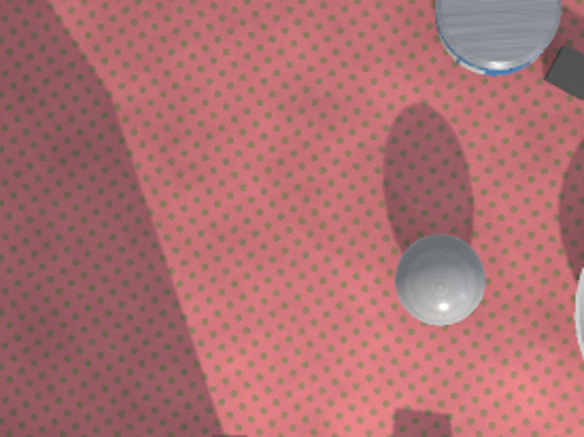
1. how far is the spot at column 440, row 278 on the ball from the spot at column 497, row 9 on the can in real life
182 mm
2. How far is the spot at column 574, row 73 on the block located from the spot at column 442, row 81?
93 mm
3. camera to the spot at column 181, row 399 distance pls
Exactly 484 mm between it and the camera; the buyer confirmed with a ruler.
484 mm
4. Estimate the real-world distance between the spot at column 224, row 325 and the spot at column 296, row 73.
192 mm
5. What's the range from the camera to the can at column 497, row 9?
378 mm
